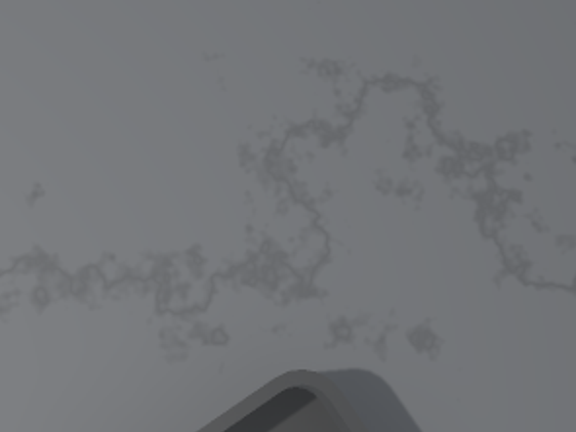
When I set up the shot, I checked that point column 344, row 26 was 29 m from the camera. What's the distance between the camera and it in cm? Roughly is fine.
It looks closer to 29 cm, so I'd double-check that 29 m.
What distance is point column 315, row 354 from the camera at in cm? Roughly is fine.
26 cm
